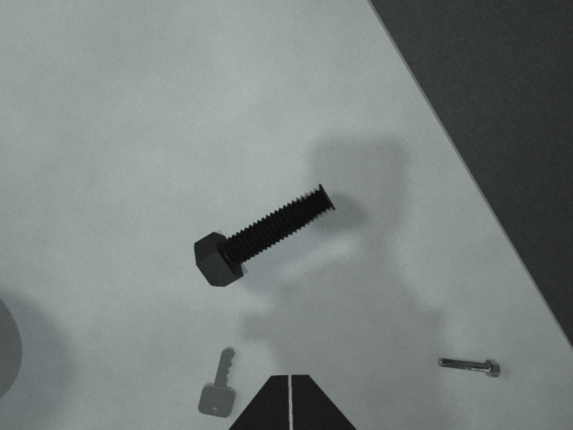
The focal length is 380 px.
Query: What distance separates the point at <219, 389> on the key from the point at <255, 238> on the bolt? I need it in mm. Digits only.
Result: 105
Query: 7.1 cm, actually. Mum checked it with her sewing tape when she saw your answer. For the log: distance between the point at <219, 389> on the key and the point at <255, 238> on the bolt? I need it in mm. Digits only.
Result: 71
